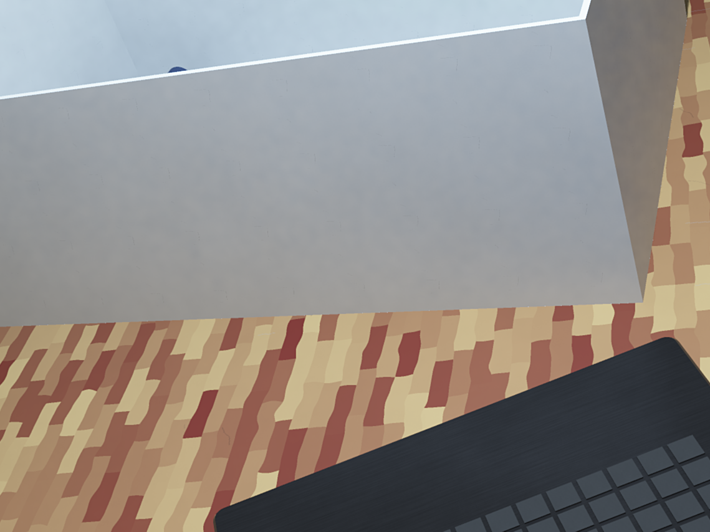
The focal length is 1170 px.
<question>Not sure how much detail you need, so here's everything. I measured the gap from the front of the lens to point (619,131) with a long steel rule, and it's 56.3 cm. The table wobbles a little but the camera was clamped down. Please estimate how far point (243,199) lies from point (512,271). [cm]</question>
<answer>14.9</answer>
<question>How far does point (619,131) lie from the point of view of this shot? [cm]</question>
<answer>56.3</answer>
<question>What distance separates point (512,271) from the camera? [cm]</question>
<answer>61</answer>
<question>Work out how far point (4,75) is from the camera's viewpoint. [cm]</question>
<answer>82.2</answer>
